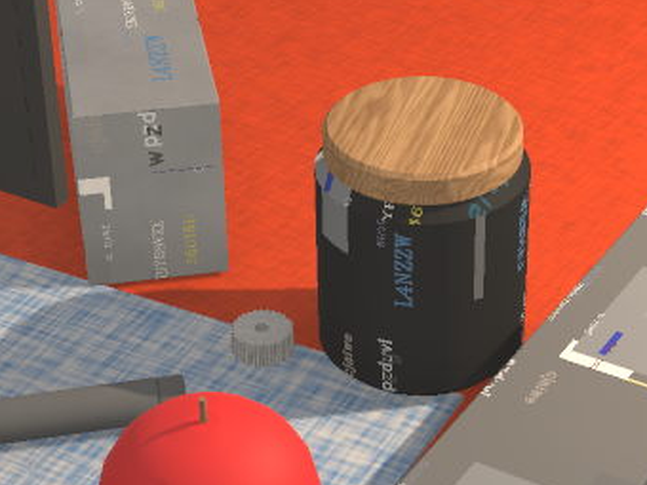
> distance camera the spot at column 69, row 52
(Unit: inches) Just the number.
36.9
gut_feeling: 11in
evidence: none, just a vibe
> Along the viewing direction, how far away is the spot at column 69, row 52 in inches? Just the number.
36.9
